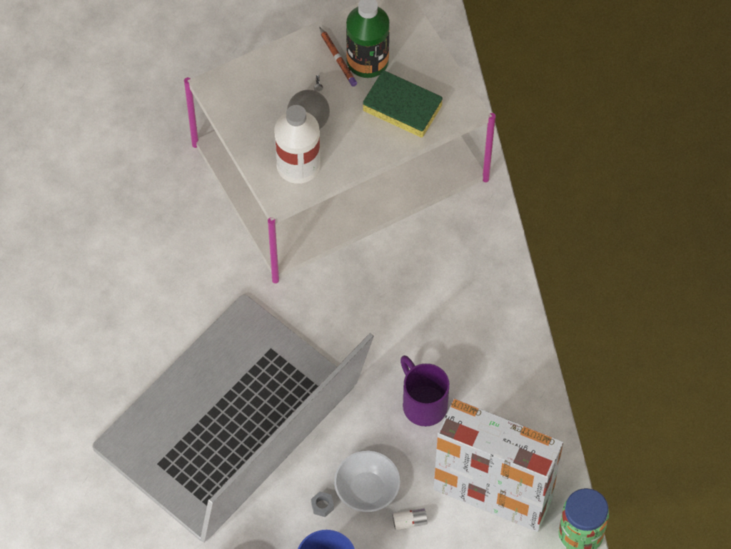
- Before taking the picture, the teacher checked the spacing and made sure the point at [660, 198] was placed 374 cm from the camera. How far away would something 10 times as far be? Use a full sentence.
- Going by the figure you gave, it's 3740 cm.
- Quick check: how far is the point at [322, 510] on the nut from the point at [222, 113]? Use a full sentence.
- The distance from the point at [322, 510] on the nut to the point at [222, 113] is 50 cm.
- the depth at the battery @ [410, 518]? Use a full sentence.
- The depth of the battery @ [410, 518] is 279 cm.
